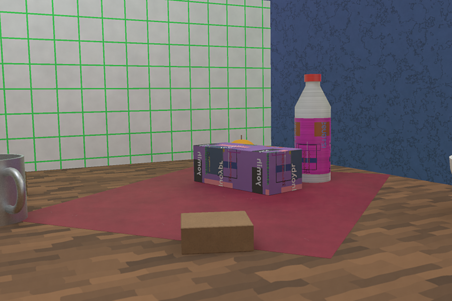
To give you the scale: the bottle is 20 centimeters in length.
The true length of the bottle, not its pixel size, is 20 centimeters.
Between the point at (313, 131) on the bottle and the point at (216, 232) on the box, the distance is 45 centimeters.
